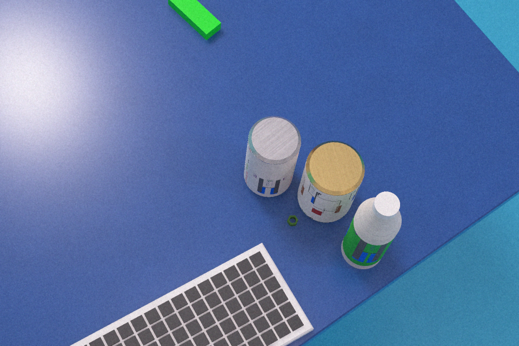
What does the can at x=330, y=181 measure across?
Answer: Approx. 71 millimeters
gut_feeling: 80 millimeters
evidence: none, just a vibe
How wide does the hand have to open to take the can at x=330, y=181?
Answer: Approx. 71 millimeters
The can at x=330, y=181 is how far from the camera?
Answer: Approx. 1114 millimeters
